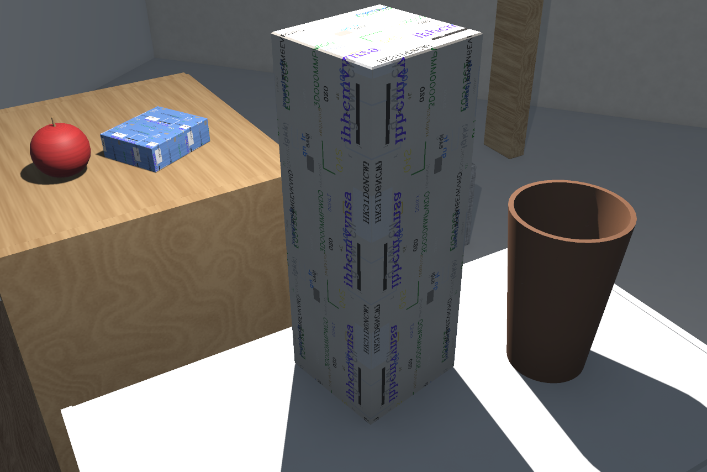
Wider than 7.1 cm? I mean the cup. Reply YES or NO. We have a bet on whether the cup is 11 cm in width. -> NO.
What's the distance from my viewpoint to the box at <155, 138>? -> 77.2 cm, roughly.
